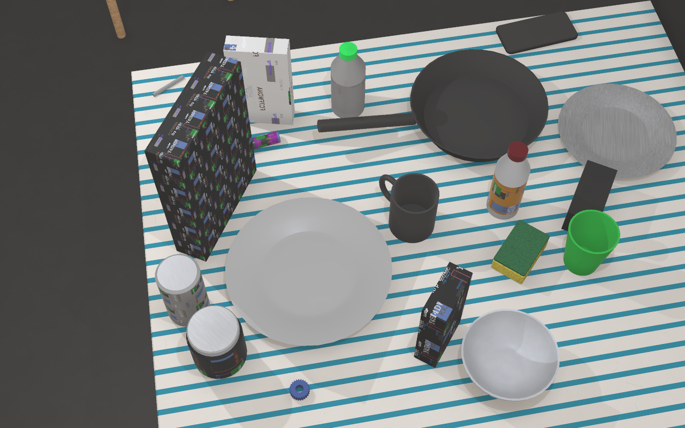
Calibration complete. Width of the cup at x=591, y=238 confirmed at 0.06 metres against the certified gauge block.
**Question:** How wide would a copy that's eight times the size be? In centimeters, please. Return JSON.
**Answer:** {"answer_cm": 48}

